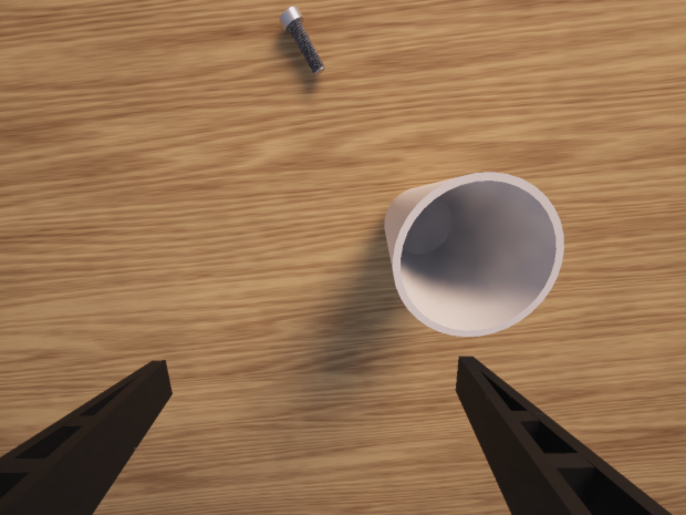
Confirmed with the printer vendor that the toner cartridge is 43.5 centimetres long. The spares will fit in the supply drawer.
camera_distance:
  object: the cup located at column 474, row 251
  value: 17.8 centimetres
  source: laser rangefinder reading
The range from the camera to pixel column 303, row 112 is 19.1 centimetres.
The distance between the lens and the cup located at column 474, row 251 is 17.8 centimetres.
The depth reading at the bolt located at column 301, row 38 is 17.2 centimetres.
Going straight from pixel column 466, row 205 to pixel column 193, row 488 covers 31.8 centimetres.
